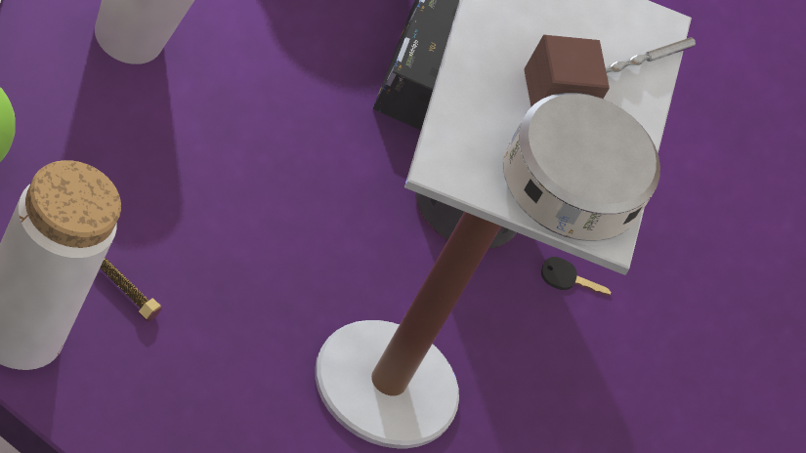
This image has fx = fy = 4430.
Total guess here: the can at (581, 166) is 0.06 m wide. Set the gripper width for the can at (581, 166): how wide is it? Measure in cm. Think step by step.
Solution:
Depth ≈ 249.8 cm
Edge pixels: (518, 128), (645, 205)
Size in the image = √((645 - 518)² + (205 - 128)²) = 149 px
Real size = depth · size in the image / focal length = 249.8 · 149 / 4430 = 8.4 cm
